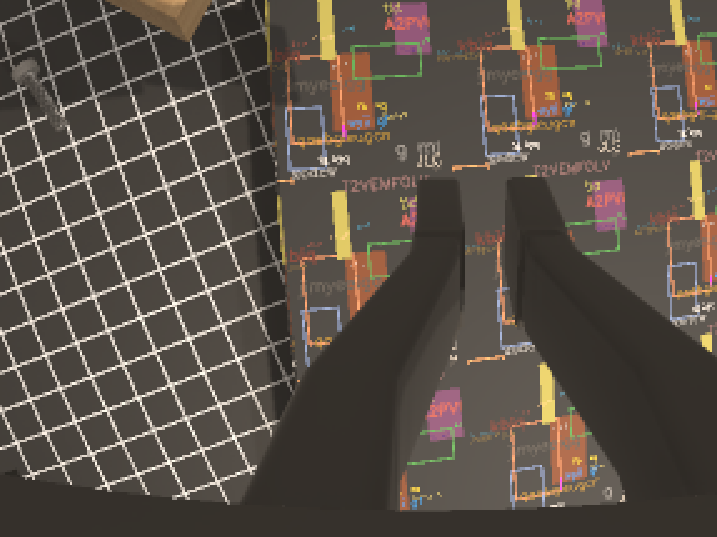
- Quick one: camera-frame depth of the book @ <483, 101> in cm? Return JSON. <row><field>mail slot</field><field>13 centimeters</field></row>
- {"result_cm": 23.1}
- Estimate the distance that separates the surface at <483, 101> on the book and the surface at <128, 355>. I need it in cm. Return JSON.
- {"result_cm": 14.2}
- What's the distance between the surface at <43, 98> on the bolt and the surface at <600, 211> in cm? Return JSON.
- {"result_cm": 18.6}
